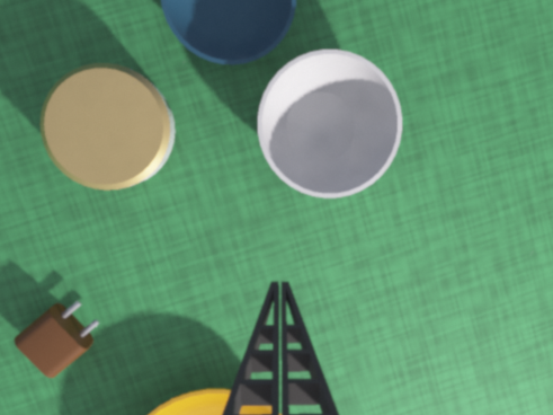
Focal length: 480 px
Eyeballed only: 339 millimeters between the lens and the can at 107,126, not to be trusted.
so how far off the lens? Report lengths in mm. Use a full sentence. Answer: The distance between the lens and the can at 107,126 is 319 millimeters.
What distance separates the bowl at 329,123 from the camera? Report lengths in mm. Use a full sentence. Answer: The distance between the lens and the bowl at 329,123 is 363 millimeters.
